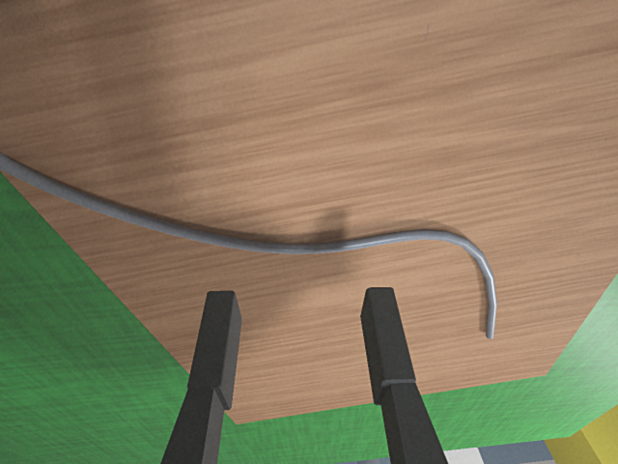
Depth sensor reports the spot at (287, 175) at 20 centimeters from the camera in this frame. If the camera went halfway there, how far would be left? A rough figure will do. It works out to 10 centimeters.
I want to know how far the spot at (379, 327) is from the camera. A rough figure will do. 14 centimeters.
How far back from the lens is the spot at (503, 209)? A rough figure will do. 23 centimeters.
